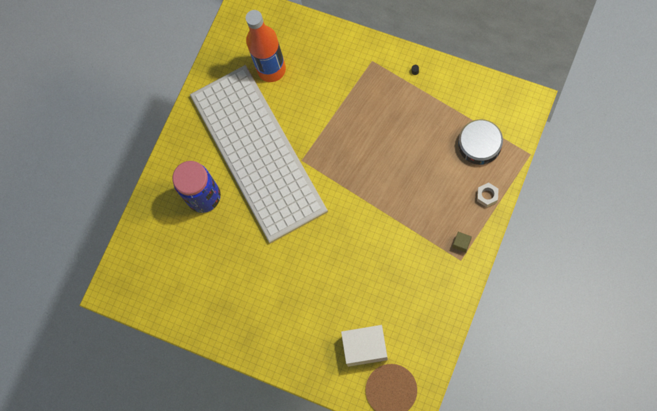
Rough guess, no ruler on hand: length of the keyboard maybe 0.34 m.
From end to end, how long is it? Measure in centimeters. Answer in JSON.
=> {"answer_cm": 36}
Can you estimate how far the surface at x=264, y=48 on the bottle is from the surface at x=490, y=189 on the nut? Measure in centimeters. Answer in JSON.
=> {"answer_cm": 51}
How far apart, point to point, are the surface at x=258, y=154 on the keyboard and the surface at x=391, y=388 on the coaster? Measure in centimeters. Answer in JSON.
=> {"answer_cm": 53}
